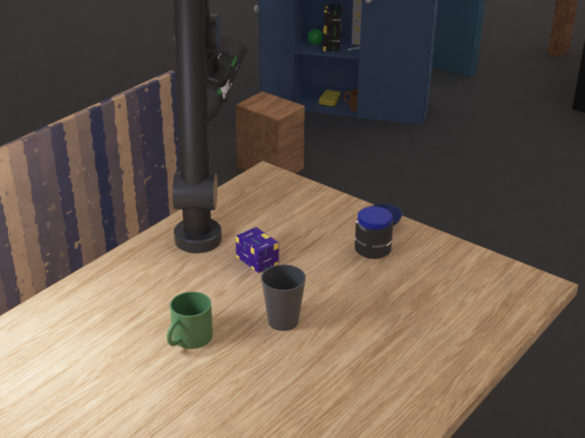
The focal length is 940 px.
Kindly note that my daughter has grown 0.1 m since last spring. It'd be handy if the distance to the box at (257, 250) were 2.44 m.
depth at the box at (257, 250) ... 2.04 m.
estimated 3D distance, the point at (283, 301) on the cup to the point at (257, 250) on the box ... 0.22 m.
